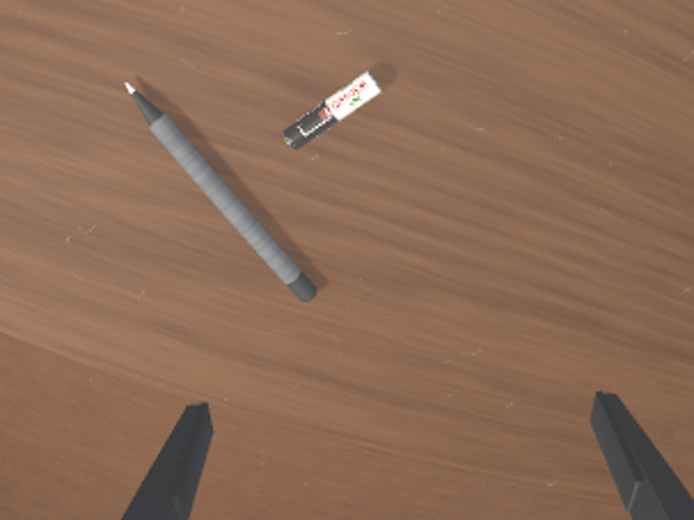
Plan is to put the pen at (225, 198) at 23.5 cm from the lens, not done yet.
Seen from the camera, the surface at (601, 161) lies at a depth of 27.5 cm.
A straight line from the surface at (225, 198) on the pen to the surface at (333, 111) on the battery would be 6.1 cm long.
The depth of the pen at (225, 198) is 27.9 cm.
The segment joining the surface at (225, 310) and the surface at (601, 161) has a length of 19.2 cm.
